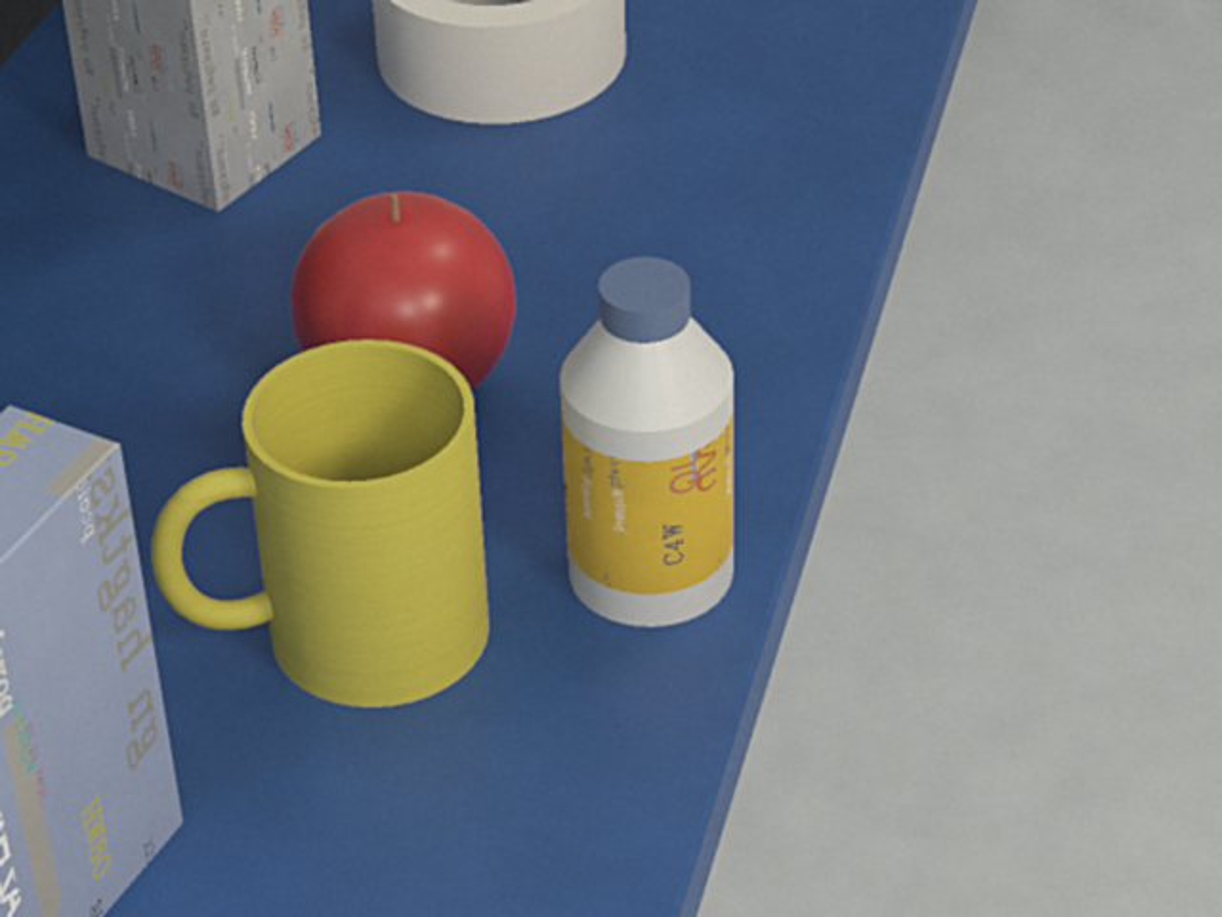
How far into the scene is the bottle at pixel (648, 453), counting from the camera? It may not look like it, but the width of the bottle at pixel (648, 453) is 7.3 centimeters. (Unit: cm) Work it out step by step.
Real size ≈ 7.3 cm (as stated)
Edges: (564, 442), (732, 442)
Apparent size = 732 - 564 = 168 px
Focal length ≈ 3150 px
Distance from the camera = focal length * real size / apparent size = 3150 * 7.3 / 168 = 136.9 cm
